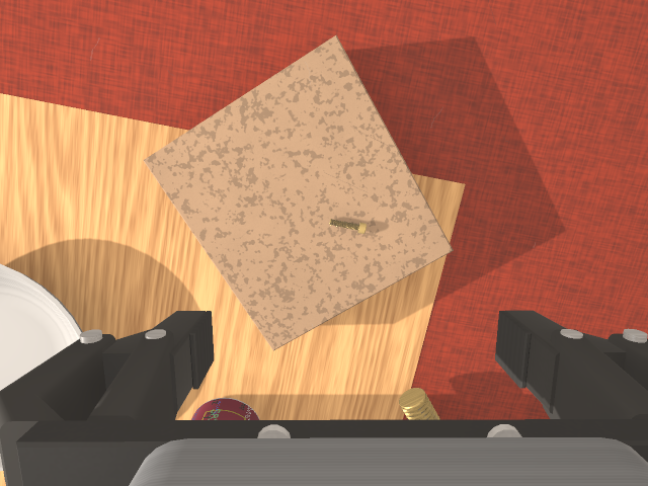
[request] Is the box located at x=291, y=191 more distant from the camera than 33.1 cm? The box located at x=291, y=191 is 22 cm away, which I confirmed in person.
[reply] no
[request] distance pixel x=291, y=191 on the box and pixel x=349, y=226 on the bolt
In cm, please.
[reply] 3.7 cm
